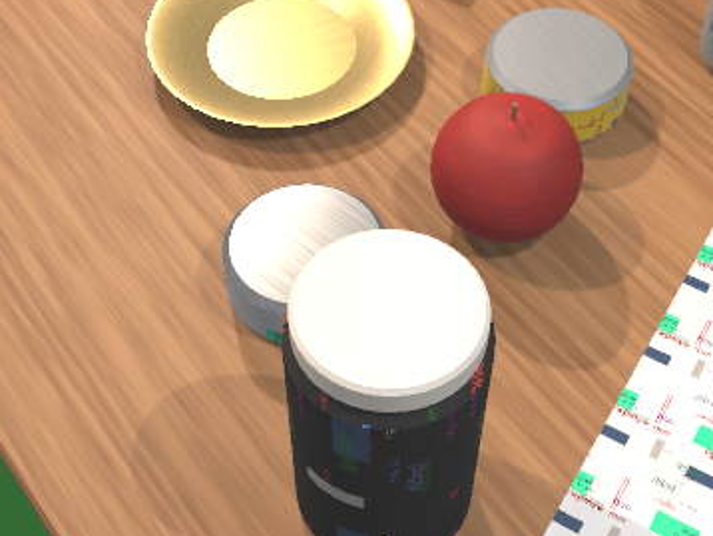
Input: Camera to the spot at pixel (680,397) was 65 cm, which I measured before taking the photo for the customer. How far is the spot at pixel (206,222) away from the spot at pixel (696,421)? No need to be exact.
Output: 31 cm
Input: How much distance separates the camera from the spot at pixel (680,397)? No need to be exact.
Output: Depth: 65 cm.
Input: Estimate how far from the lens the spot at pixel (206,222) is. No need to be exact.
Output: That's 73 cm.
